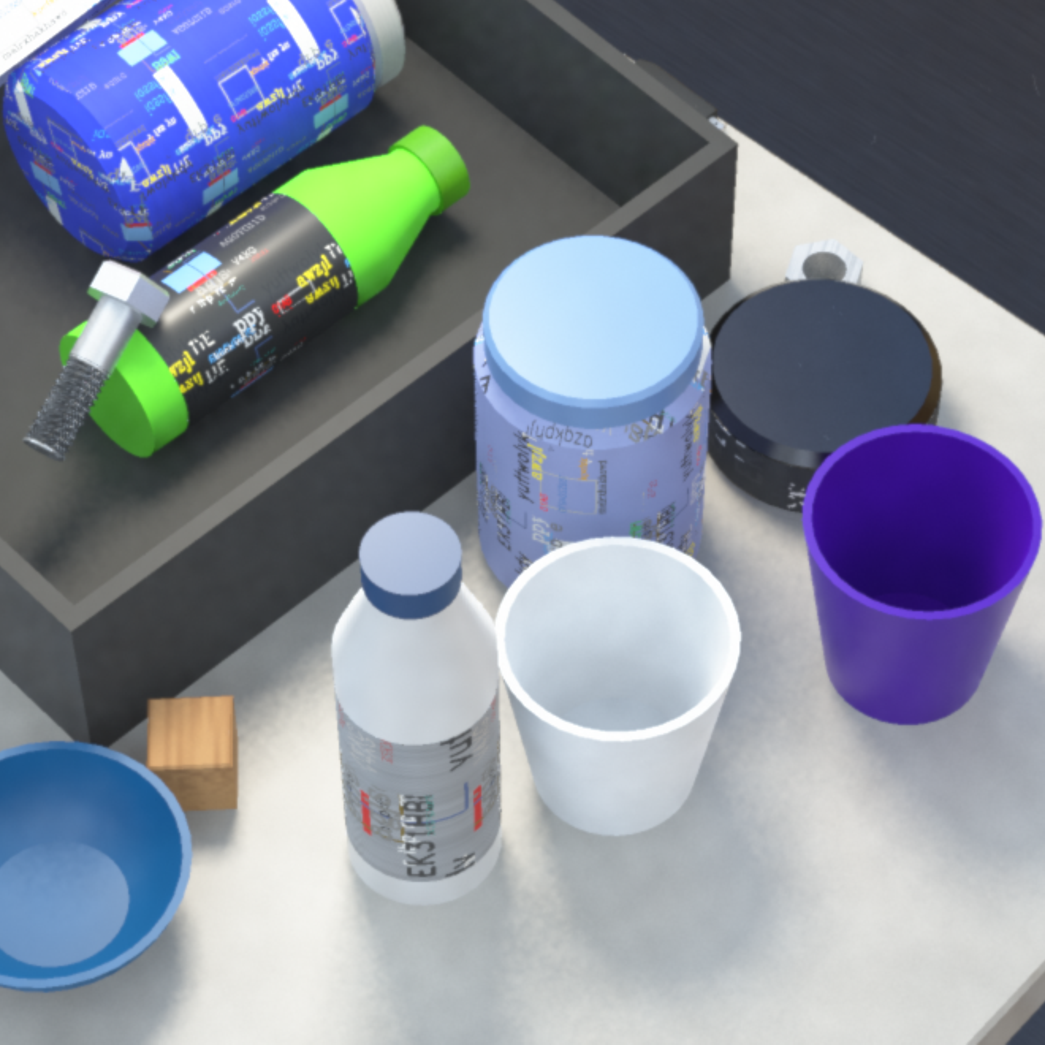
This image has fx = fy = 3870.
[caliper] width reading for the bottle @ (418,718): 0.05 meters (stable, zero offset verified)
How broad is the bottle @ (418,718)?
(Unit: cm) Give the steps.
True span = 5.0 cm (your figure)
There's nothing to calculate: the width is 5.0 cm.
